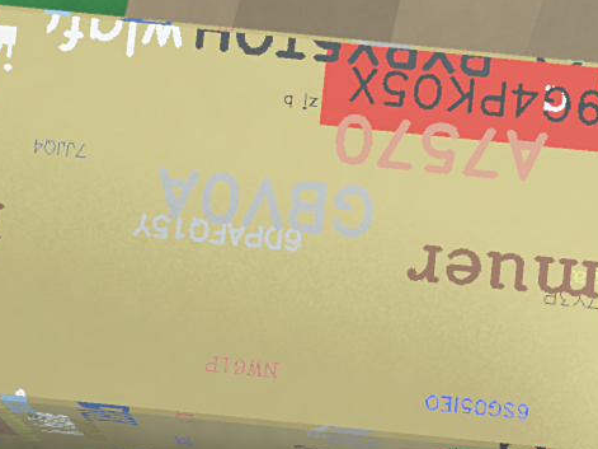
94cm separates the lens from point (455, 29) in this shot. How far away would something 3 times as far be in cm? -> 282 cm
